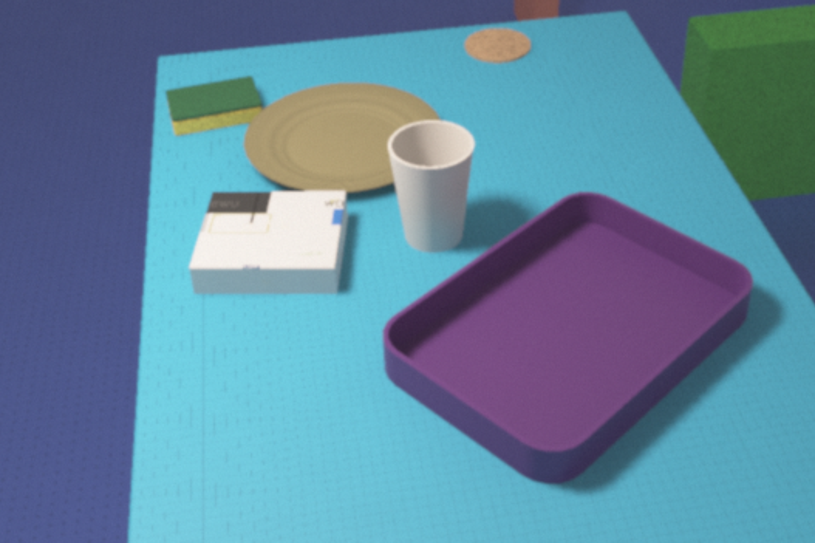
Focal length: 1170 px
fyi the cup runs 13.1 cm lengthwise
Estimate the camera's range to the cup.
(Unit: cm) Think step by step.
Real span ≈ 13.1 cm (your figure)
Opposite edges: (431, 121), (431, 251)
Span in the image = 251 − 121 = 130 px
Distance = focal length × real span / span in the image = 1170 × 13.1 / 130 = 117.9 cm
